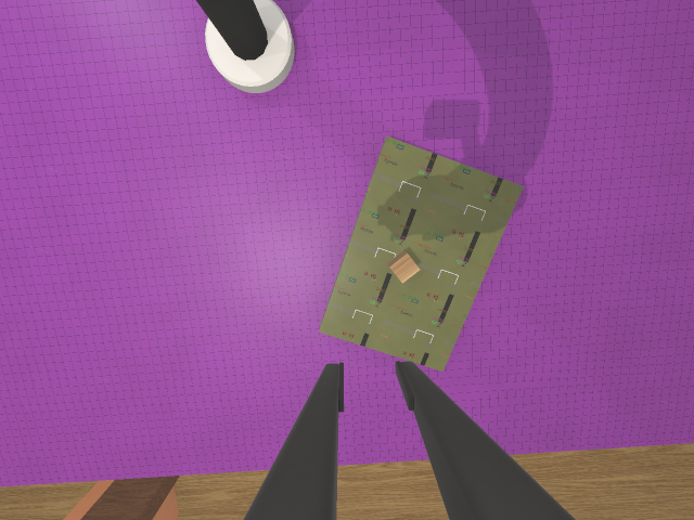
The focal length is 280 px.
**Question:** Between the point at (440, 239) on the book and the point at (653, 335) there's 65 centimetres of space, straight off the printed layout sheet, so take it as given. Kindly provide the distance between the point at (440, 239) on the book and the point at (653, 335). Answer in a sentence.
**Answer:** The direct distance between the point at (440, 239) on the book and the point at (653, 335) works out to 65 centimetres.

